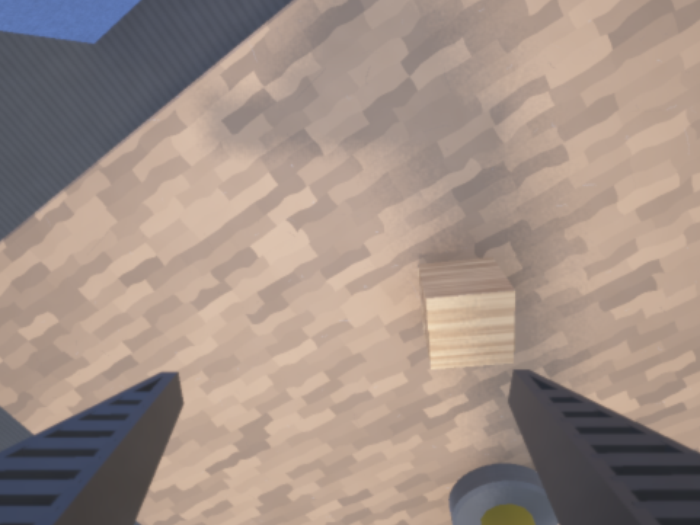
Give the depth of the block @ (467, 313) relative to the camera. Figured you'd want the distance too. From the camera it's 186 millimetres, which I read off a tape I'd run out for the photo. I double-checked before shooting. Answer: 186 millimetres
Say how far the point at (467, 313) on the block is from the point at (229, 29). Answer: 593 millimetres
